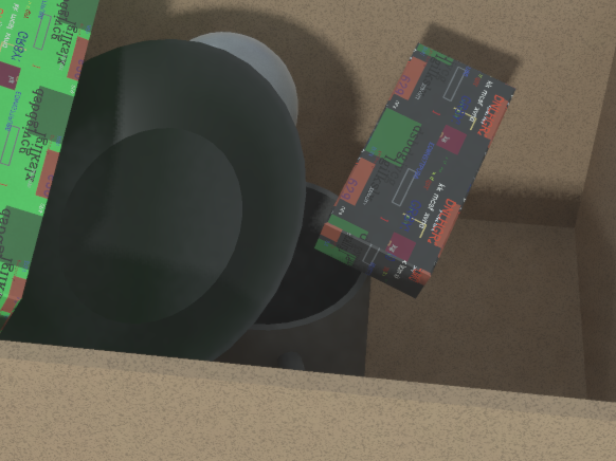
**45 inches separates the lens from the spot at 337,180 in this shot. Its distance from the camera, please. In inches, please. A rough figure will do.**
45 inches

